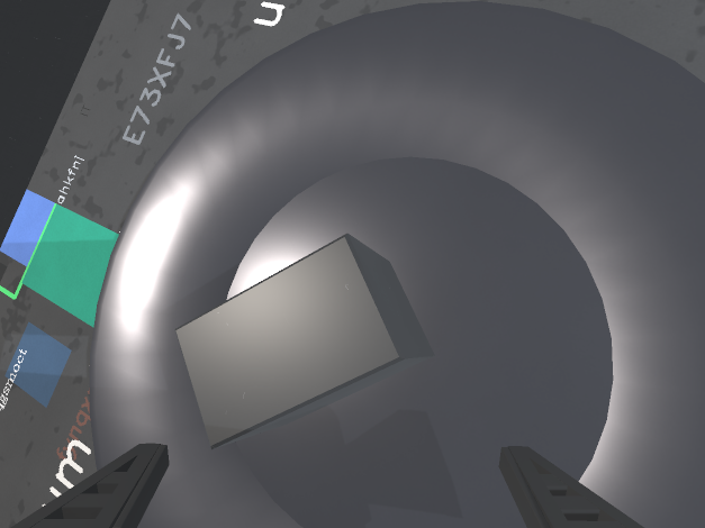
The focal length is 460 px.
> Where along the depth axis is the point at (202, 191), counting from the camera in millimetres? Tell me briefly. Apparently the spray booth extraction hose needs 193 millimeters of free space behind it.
The depth is 173 mm.
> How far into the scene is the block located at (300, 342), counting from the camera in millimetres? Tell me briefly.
111 mm or so.
